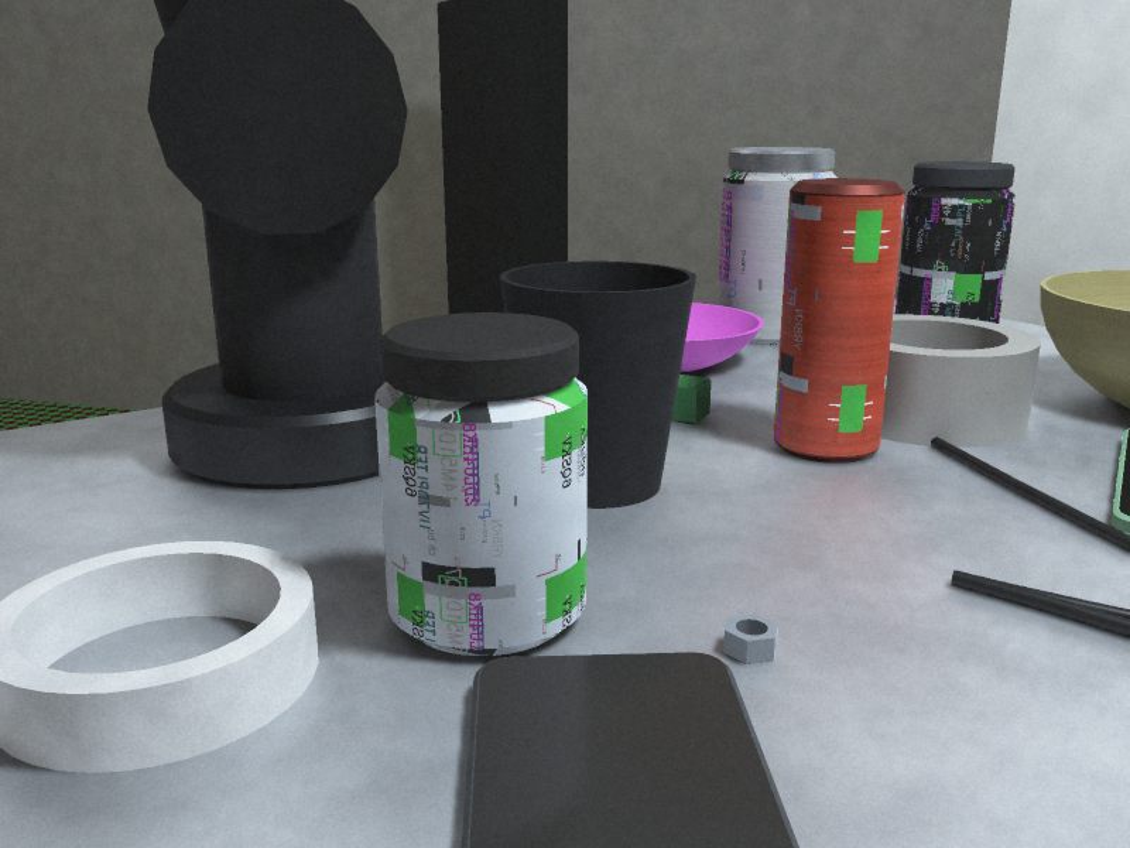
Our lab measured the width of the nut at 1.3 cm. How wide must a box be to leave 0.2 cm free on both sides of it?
1.7 cm.
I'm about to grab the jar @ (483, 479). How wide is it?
5.2 cm.
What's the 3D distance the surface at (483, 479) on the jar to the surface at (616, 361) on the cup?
10.3 cm.
